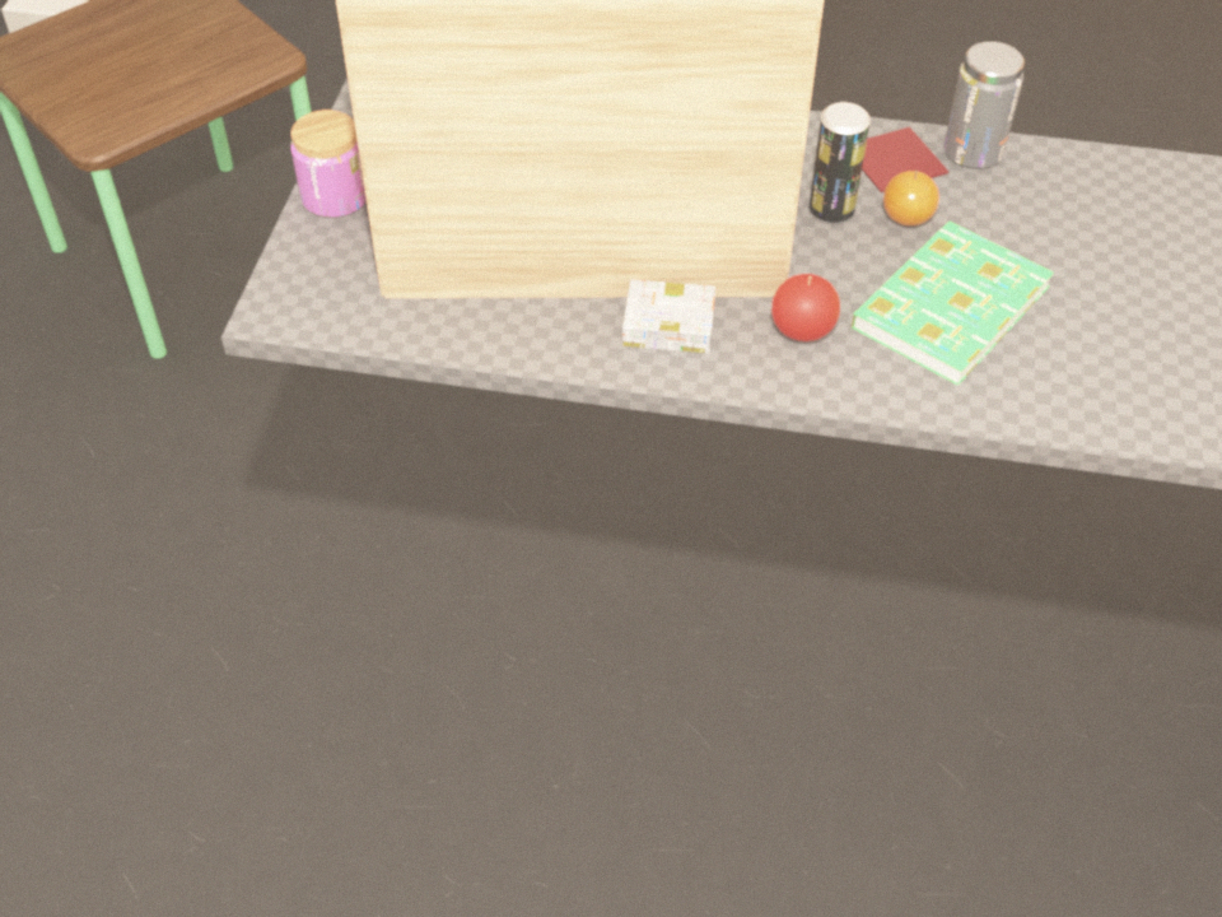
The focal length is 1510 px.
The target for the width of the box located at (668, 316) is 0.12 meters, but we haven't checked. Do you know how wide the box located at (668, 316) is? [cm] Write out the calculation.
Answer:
Depth ~ 157.7 cm
Opposite edges: (626, 312), (712, 319)
Size in the image = sqrt((712 - 626)**2 + (319 - 312)**2) = 86 px
True size = depth * size in the image / focal length = 157.7 * 86 / 1510 = 9.0 cm
